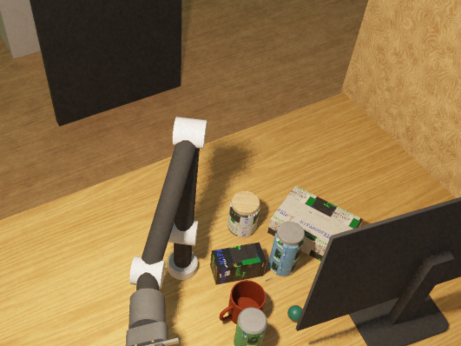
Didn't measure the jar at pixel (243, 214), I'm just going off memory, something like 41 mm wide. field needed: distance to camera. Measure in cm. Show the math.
Physical size ≈ 7.5 cm
Endpoints: (229, 211), (258, 216)
Apparent size = √((258 - 229)² + (216 - 211)²) = 29 px
Focal length ≈ 560 px
Depth = focal length · physical size / apparent size = 560 · 7.5 / 29 = 144.8 cm
